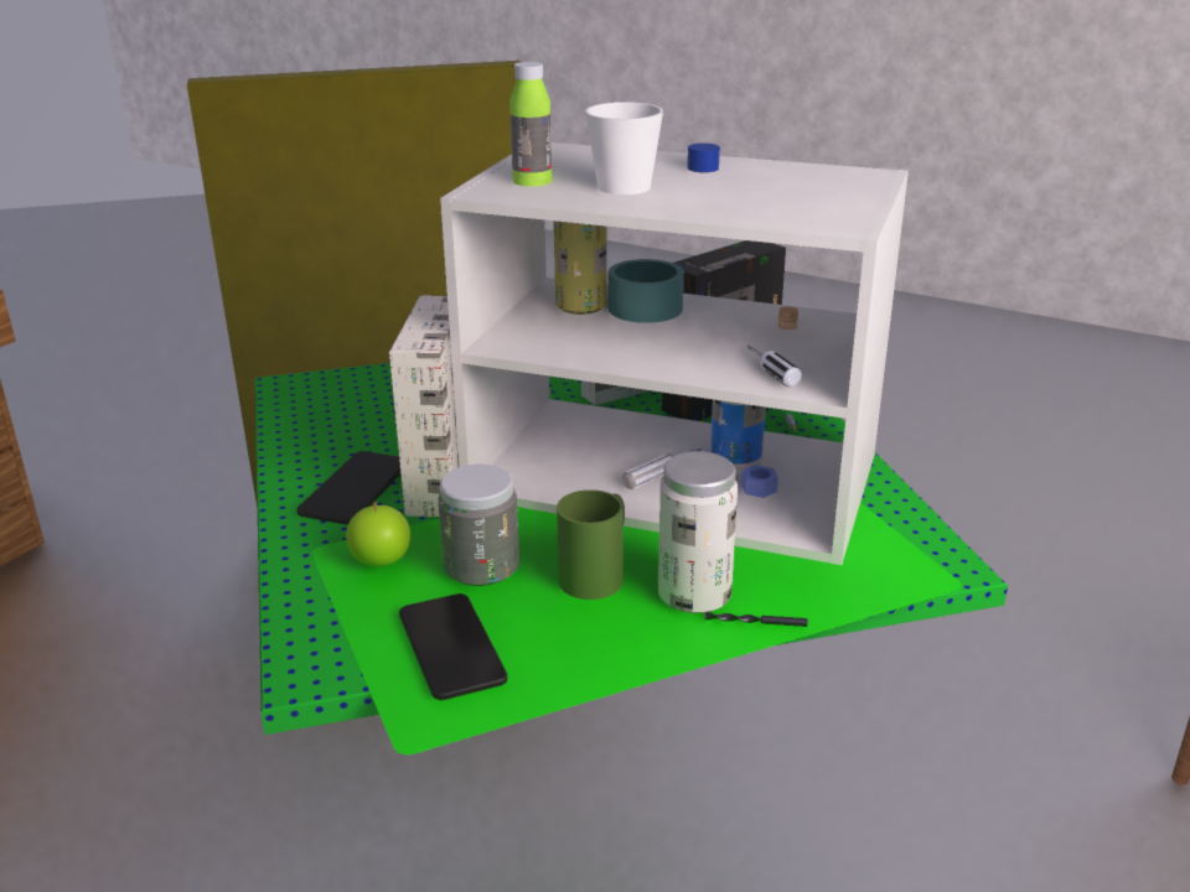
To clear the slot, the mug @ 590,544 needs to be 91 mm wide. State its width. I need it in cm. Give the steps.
Distance ≈ 121.3 cm
Edges: (558, 544), (622, 544)
Span in pixels = 622 − 558 = 64 px
Focal length ≈ 1180 px
Real span = distance × span in pixels / focal length = 121.3 × 64 / 1180 = 6.6 cm
